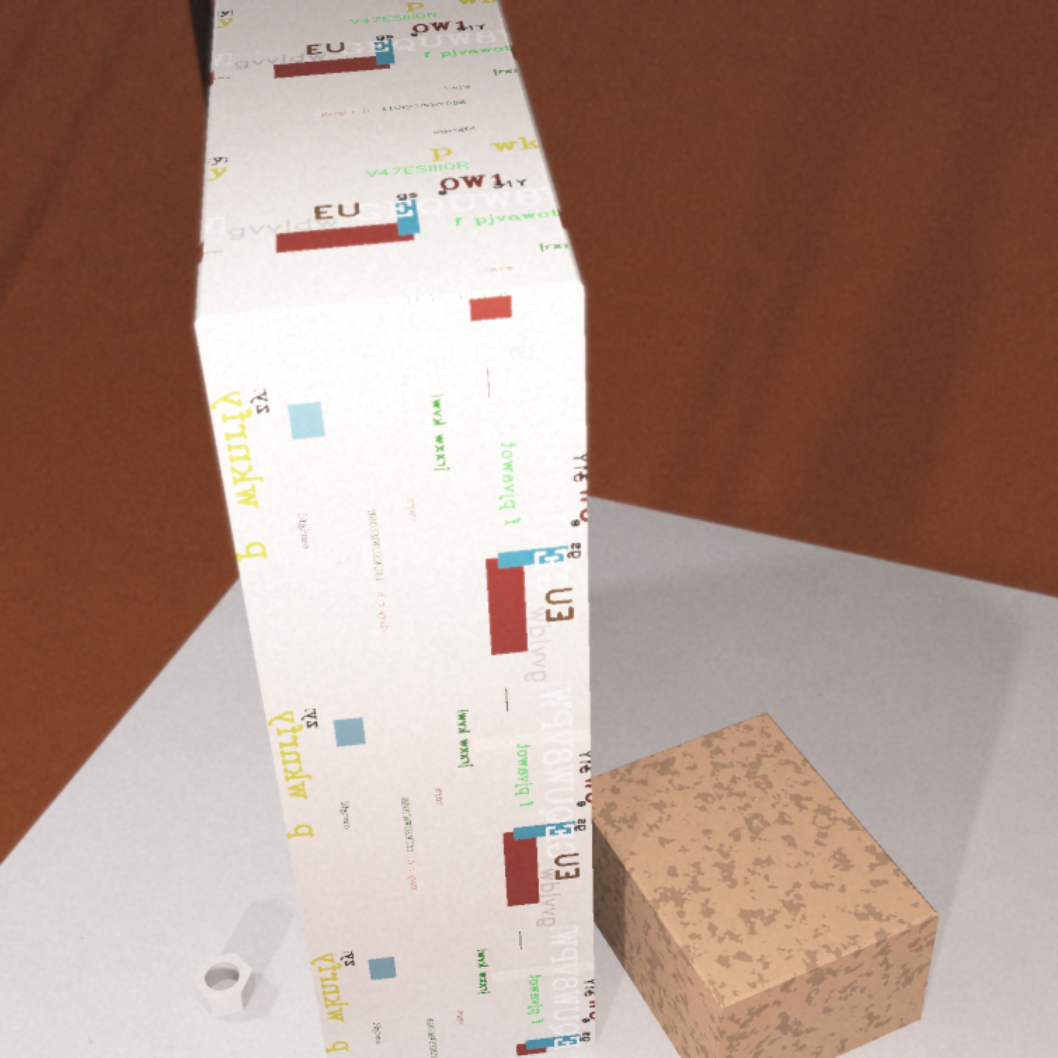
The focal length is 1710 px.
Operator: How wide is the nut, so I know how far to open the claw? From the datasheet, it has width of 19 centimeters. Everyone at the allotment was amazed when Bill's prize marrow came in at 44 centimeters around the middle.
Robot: I think there's been a mix-up: it looks like 1.4 centimeters, not 19 centimeters.
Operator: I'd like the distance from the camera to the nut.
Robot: 42.2 centimeters
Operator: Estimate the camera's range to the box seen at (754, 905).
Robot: 38.5 centimeters
